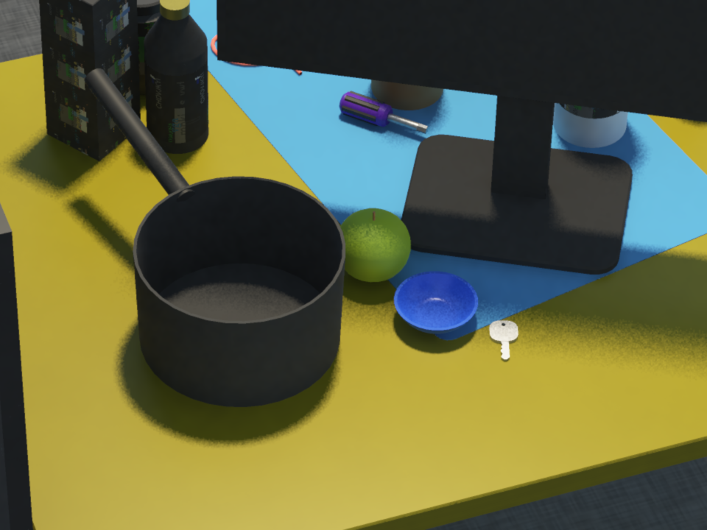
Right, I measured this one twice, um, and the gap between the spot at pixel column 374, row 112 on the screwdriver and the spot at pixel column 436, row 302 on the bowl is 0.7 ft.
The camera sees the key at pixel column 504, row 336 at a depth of 8.5 ft.
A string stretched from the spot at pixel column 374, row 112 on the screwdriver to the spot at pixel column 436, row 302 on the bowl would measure 0.7 ft.
